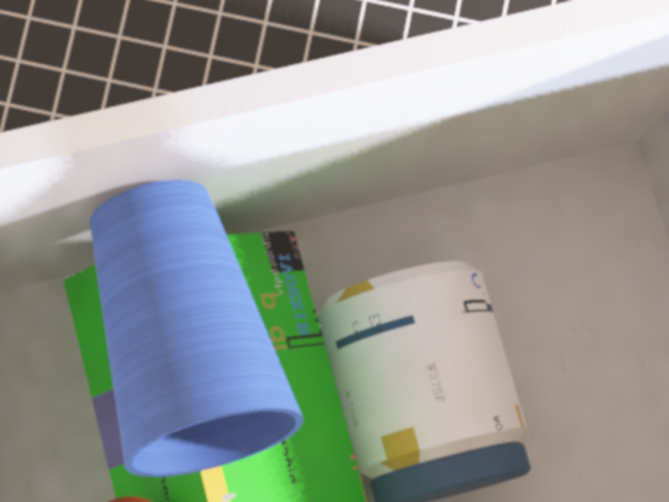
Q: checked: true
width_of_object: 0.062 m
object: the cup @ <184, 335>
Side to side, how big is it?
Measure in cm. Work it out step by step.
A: Physical size = 6.2 cm (as stated)
There's nothing to calculate: the width is 6.2 cm.
